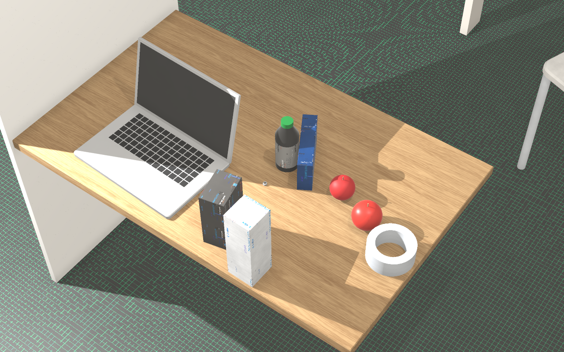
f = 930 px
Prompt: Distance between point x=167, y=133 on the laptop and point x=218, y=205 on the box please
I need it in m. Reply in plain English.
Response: That's roughly 0.41 metres.

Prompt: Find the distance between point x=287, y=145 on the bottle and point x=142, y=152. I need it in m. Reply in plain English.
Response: Straight line: 0.38 metres.

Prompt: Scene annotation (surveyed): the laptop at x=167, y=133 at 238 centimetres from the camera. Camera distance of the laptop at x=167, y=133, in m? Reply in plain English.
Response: That's given as 2.38 metres.

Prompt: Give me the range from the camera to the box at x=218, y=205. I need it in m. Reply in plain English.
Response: Depth: 2.04 metres.

